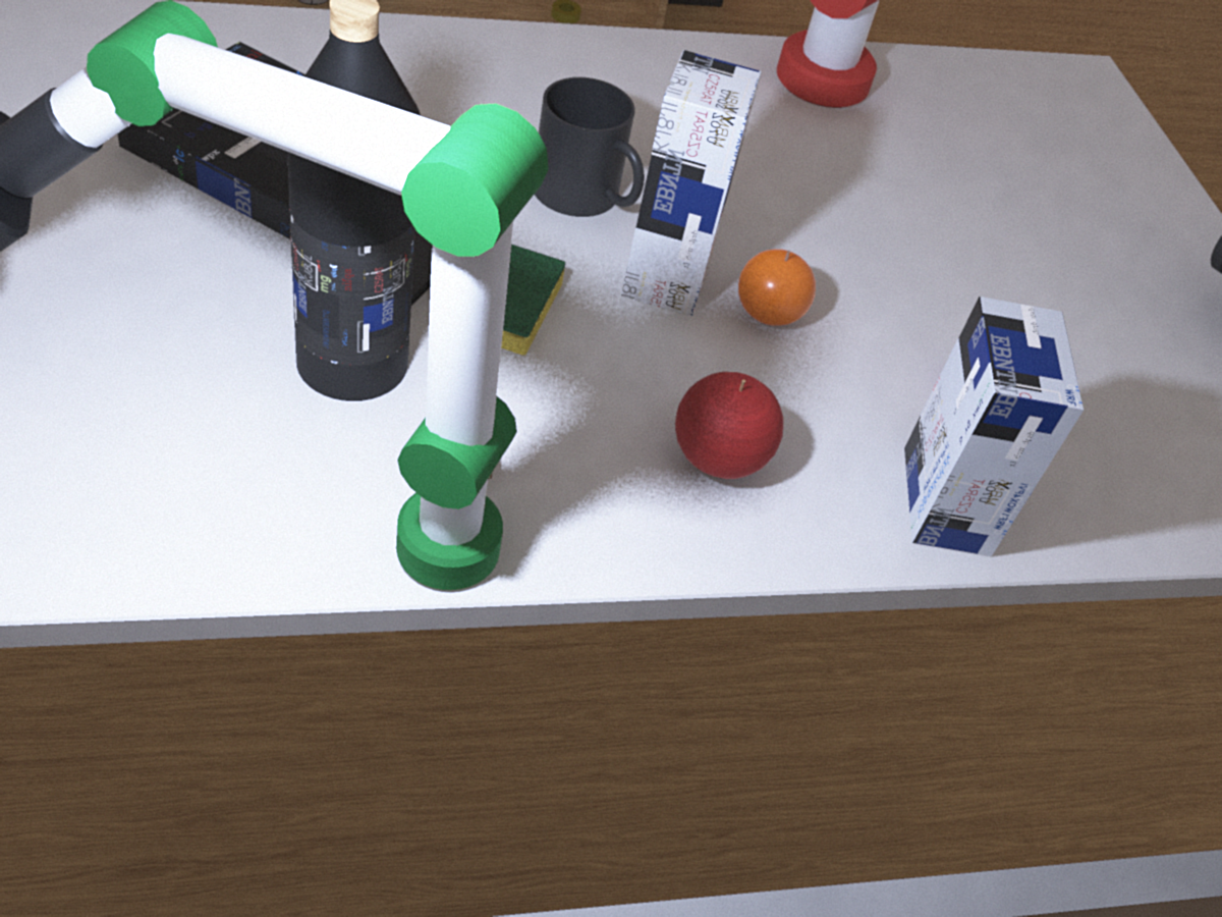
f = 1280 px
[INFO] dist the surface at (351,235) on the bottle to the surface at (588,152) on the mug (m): 0.327
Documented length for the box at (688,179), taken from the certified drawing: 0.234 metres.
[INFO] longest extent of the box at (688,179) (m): 0.234
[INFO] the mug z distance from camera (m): 1.238
